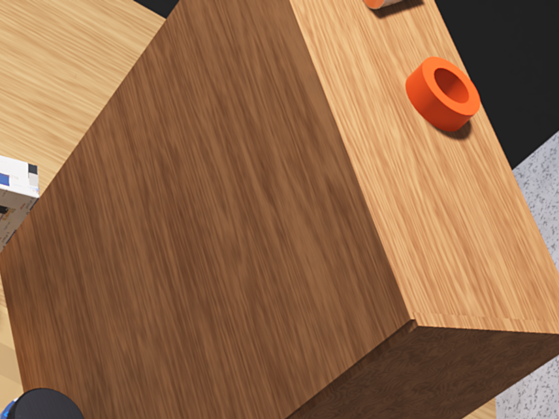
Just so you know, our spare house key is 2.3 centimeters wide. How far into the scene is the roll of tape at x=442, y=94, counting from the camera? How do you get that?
True span ≈ 5.1 cm
Endpoints: (416, 68), (467, 119)
Span in the image = √((467 − 416)² + (119 − 68)²) = 72 px
Focal length ≈ 1130 px
Distance = focal length × true span ÷ span in the image = 1130 × 5.1 ÷ 72 = 80.0 cm
